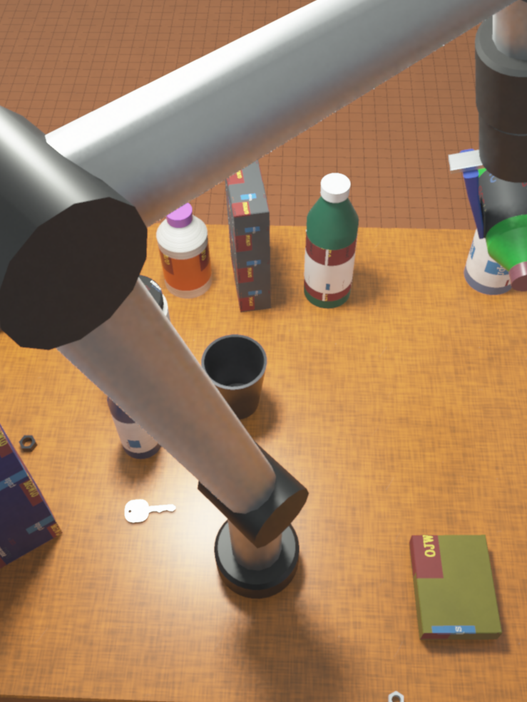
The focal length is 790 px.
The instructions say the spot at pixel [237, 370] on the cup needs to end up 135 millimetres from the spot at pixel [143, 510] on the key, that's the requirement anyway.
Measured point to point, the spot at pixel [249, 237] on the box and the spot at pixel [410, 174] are 1204 millimetres apart.
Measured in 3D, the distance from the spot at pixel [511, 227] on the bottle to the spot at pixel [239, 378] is 339 millimetres.
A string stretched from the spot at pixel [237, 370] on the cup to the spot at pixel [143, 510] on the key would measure 182 millimetres.
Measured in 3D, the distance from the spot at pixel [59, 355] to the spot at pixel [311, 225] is 328 millimetres.
